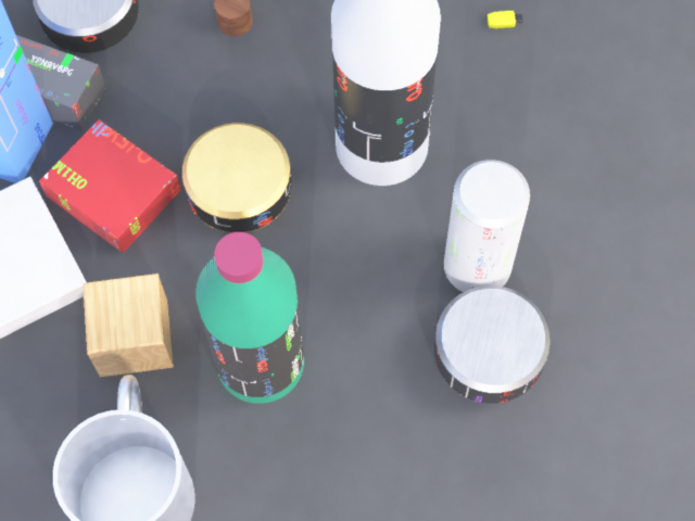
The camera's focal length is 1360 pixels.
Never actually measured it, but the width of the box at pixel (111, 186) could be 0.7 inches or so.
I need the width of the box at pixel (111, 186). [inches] roughly 3.4 inches
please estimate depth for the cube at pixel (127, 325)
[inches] roughly 39.1 inches
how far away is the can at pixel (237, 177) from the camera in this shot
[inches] roughly 41.8 inches
